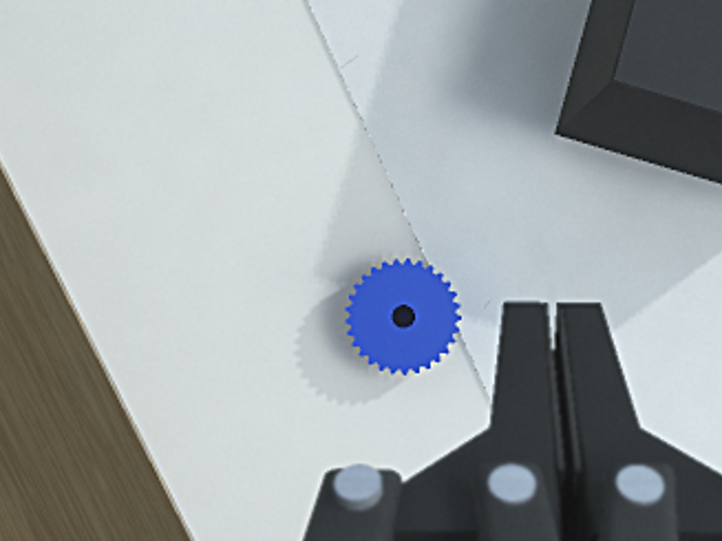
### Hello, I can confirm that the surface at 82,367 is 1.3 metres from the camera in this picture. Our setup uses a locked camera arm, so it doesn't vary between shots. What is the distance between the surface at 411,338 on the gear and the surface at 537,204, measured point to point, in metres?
0.095 metres.

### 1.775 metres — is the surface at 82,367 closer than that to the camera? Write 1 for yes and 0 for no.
1

